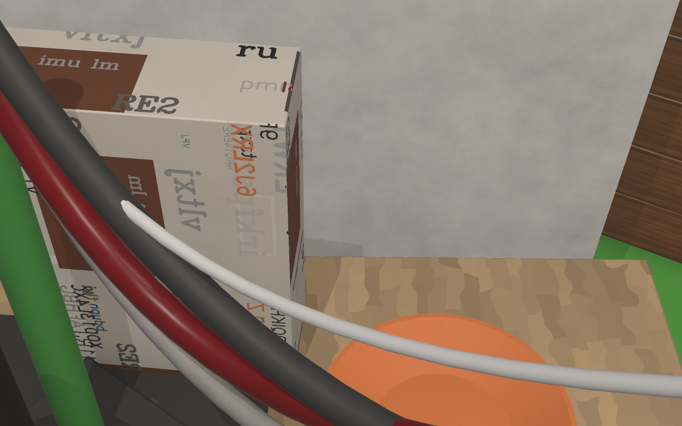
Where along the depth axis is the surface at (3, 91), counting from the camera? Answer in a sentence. The depth is 0.299 m.
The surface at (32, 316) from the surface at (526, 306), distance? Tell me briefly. approx 0.336 m
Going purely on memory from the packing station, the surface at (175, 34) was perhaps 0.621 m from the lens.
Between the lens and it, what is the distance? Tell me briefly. Estimated at 0.635 m.
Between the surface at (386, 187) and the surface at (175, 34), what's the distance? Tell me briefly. Looks like 0.219 m.
